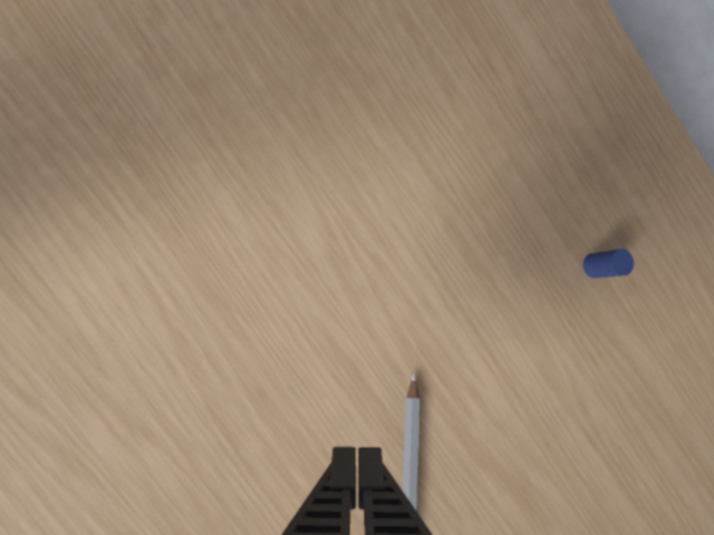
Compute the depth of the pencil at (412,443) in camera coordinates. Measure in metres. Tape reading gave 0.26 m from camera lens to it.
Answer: 0.26 m
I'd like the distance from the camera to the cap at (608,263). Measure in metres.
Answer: 0.293 m
